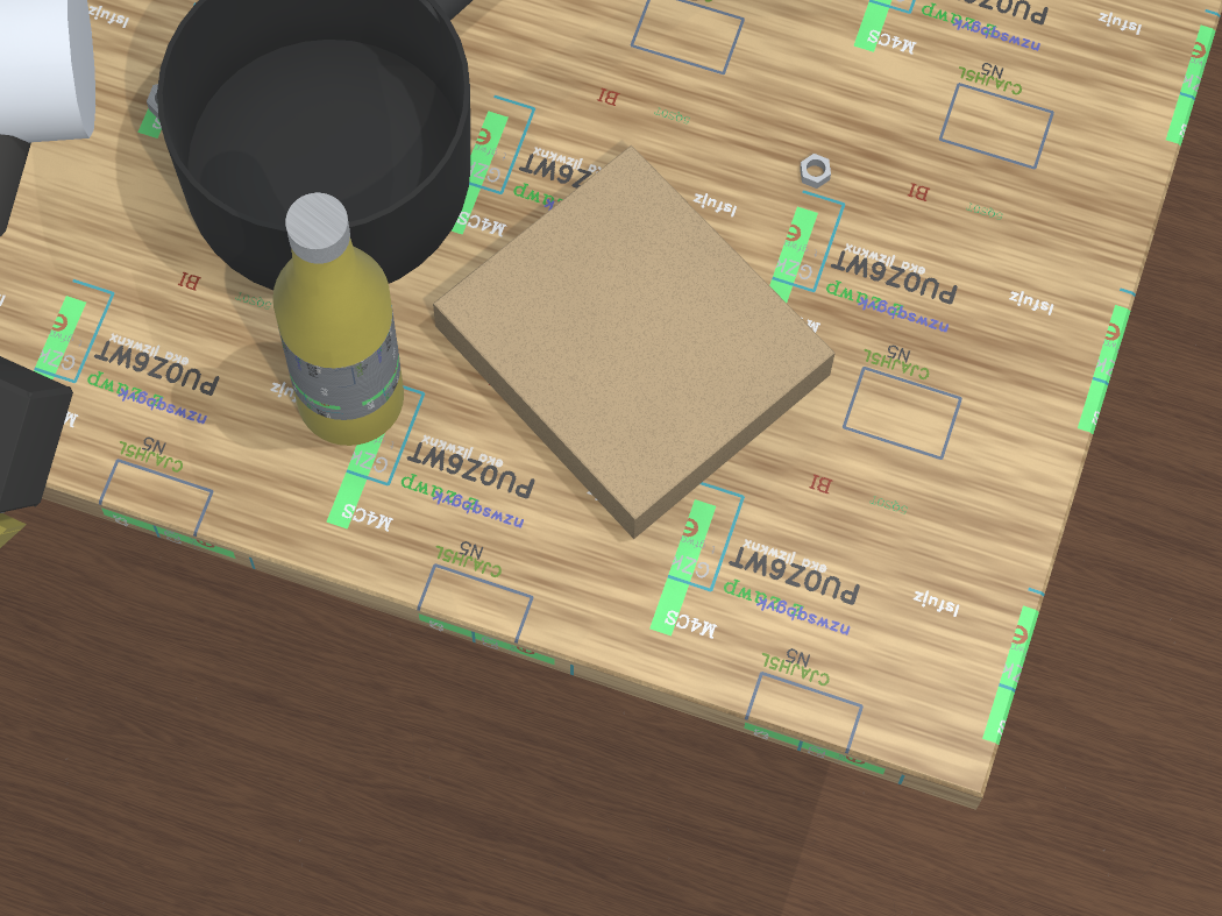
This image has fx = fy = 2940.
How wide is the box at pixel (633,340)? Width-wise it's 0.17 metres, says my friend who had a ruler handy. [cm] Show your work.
Real span = 17.0 cm, as given
So the width is 17.0 cm.
